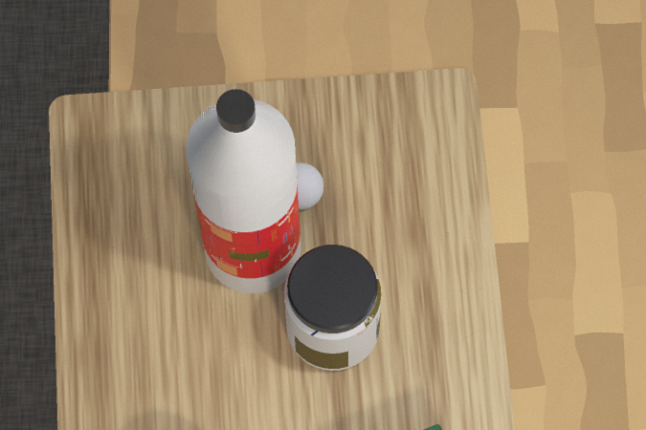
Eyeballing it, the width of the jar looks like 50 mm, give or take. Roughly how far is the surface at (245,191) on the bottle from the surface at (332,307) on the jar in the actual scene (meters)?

0.15

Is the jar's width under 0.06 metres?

Nope.

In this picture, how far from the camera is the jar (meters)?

1.72

